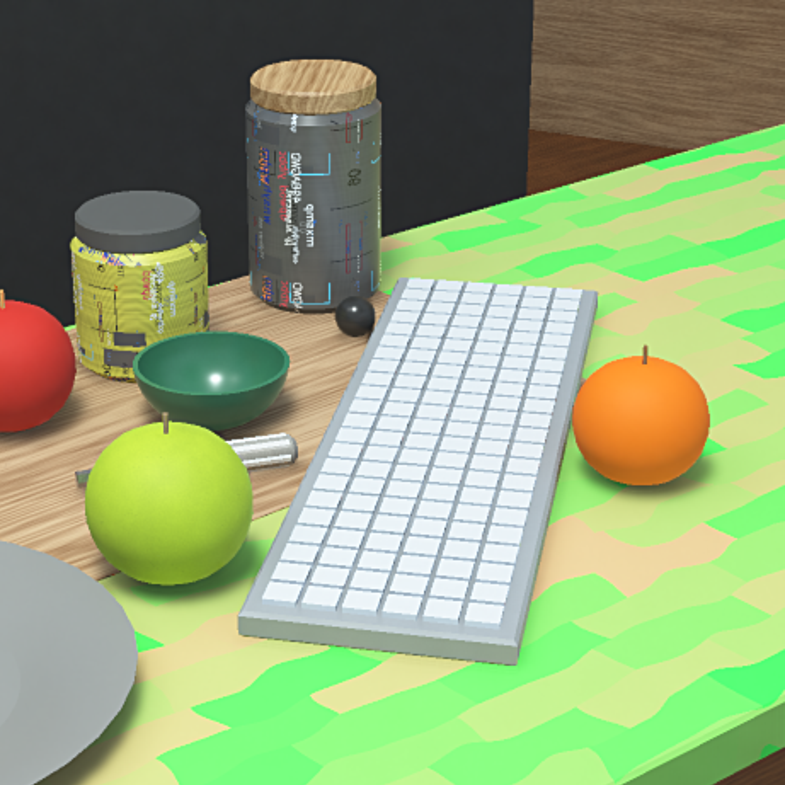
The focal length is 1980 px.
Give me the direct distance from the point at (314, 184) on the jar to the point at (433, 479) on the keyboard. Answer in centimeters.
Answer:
27.6 centimetres
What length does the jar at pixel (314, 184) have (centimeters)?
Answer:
16.1 centimetres
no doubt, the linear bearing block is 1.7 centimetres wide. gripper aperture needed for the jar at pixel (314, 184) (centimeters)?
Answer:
8.4 centimetres
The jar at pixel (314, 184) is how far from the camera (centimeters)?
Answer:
123.7 centimetres
